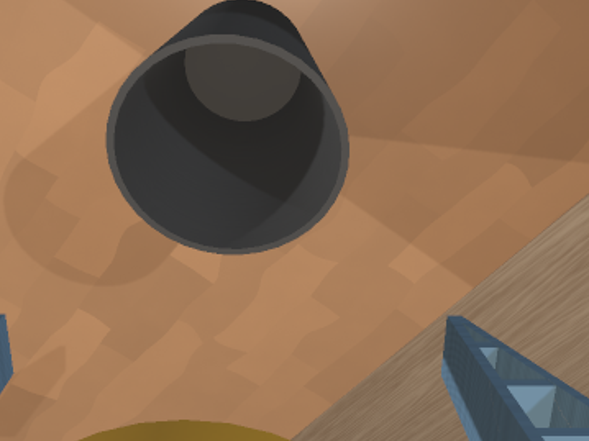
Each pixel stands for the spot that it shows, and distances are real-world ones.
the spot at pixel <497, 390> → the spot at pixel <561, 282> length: 1.216 meters
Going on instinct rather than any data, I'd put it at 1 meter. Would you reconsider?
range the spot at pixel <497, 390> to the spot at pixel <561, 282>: 1.216 meters
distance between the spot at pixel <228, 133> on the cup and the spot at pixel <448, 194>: 0.13 meters
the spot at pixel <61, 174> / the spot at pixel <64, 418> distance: 0.207 meters
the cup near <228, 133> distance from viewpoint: 0.336 meters
